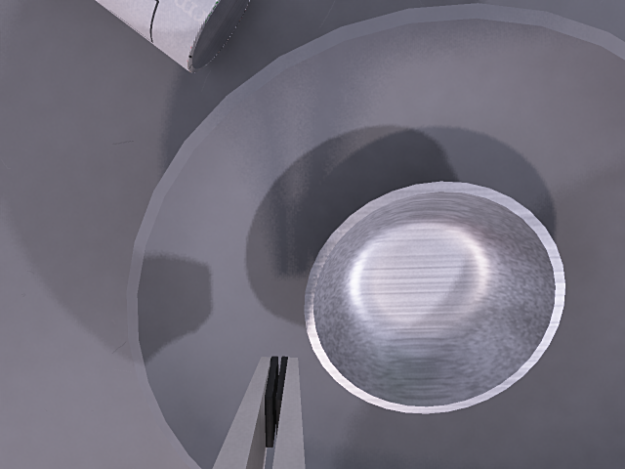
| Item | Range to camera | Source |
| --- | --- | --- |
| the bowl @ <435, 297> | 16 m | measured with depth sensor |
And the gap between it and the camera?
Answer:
16 m can't be right. It looks like about 15.5 cm.
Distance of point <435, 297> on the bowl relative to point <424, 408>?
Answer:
3.9 cm
